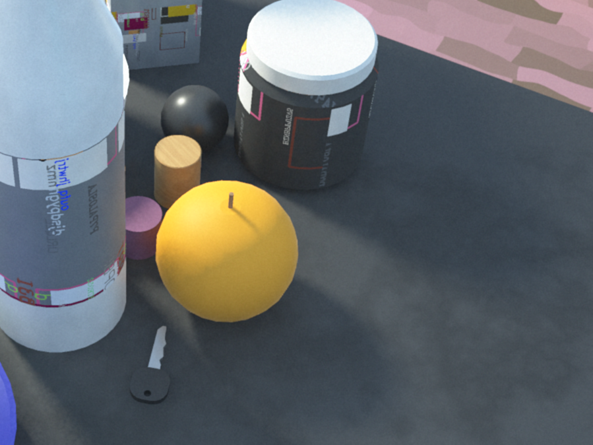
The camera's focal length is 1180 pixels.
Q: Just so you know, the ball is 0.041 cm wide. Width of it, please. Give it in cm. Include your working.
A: 0.041 cm can't be right, so I'll go by the picture.
Depth ≈ 72.7 cm
Endpoints: (165, 102), (226, 129)
Size in the image = √((226 − 165)² + (129 − 102)²) = 67 px
Actual size = depth × size in the image ÷ focal length = 72.7 × 67 ÷ 1180 = 4.1 cm
